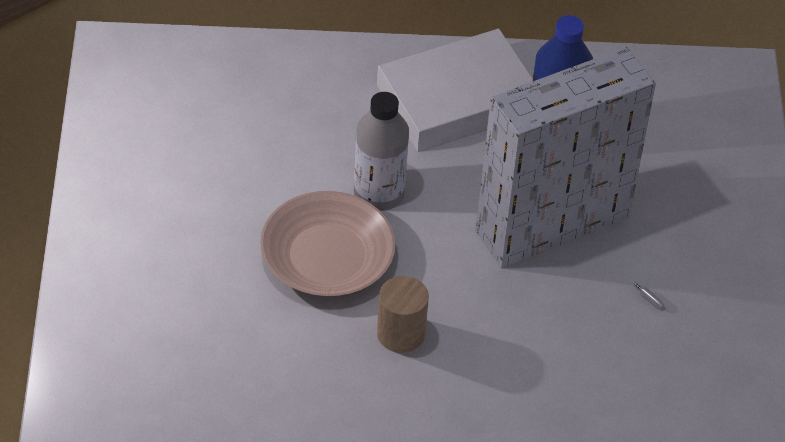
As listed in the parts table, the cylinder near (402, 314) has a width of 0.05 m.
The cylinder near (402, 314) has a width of 0.05 m.
